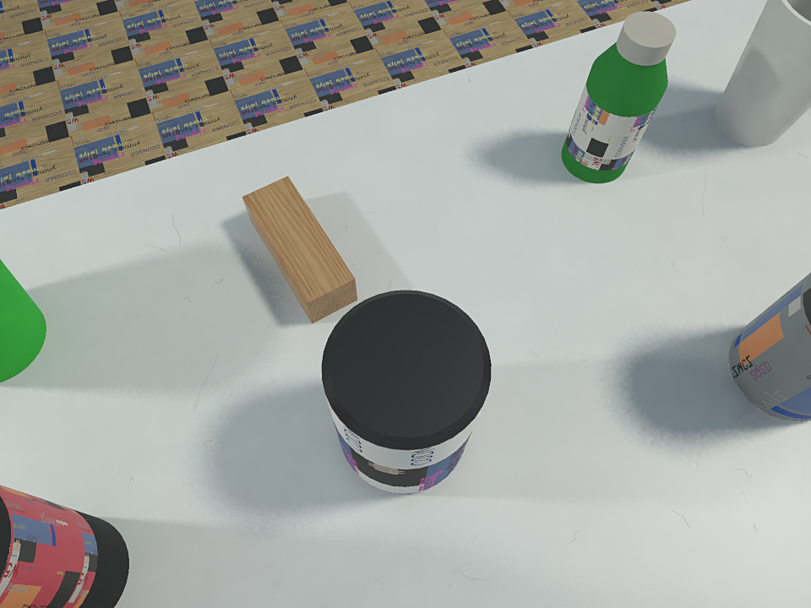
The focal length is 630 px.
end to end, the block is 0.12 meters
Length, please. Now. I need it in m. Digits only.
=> 0.12
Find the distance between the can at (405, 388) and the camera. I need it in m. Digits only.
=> 0.333
